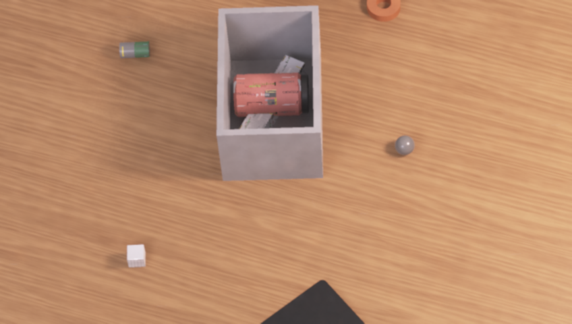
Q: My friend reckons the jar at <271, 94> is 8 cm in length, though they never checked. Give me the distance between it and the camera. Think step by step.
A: True span: about 15.0 cm
Endpoints: (233, 95), (308, 93)
Span in pixels = sqrt((308 - 233)^2 + (95 - 93)^2) = 75 px
Focal length: about 1950 px
Depth = focal length * true span / span in pixels = 1950 * 15.0 / 75 = 390.0 cm
